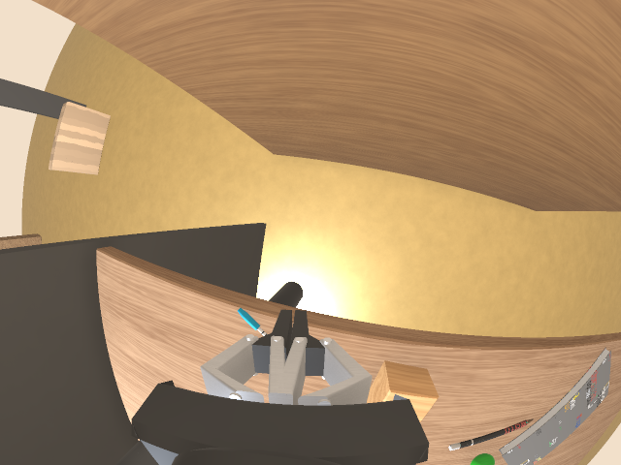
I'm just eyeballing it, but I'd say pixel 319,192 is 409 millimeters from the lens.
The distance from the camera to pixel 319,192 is 898 millimeters.
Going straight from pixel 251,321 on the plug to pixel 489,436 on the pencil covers 327 millimeters.
